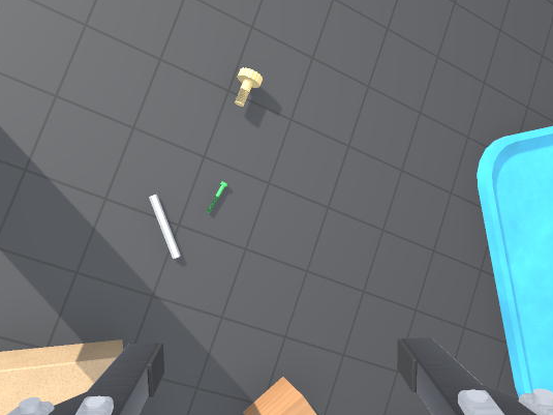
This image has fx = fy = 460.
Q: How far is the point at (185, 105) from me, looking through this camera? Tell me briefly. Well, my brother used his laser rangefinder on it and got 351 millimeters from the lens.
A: It's 351 millimeters.
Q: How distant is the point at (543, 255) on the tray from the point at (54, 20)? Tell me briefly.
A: It comes to 483 millimeters.
